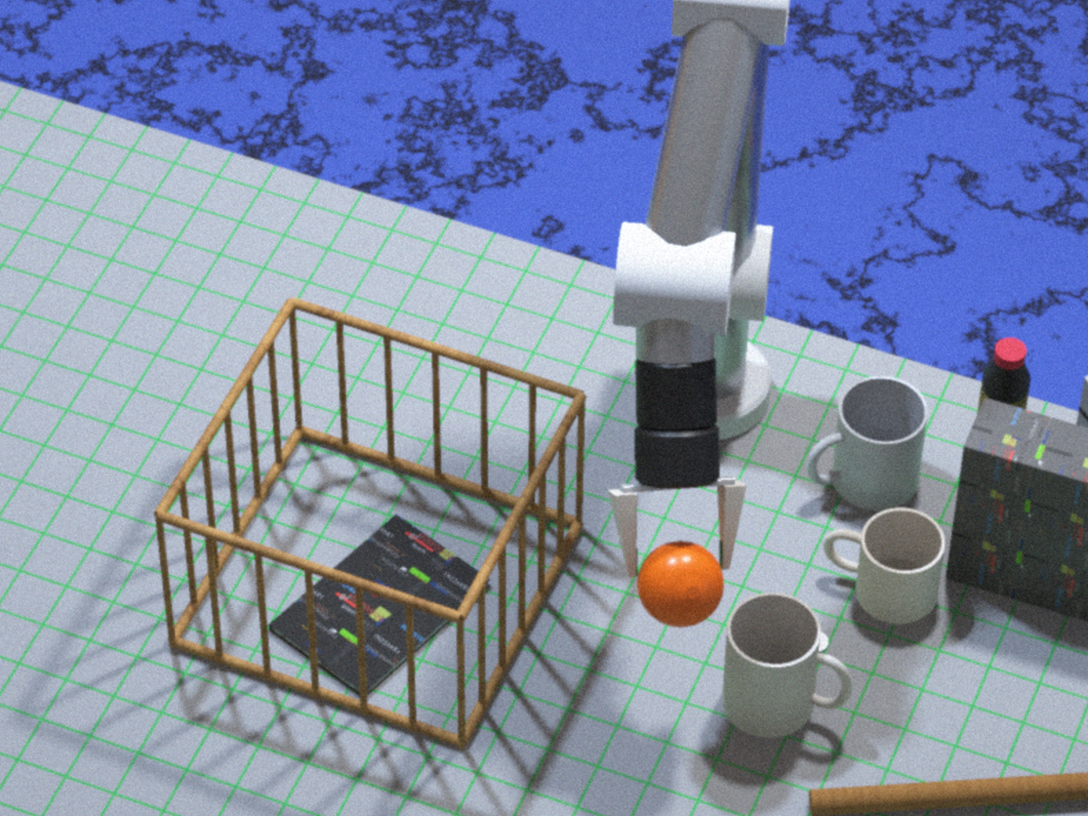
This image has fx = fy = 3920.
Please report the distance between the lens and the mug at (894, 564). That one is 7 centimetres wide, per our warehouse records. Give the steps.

True size = 7.0 cm (your figure)
Opposite edges: (857, 582), (943, 548)
Size in the image = sqrt((943 - 857)^2 + (582 - 548)^2) = 92 px
Depth = focal length * true size / size in the image = 3920 * 7.0 / 92 = 298.3 cm
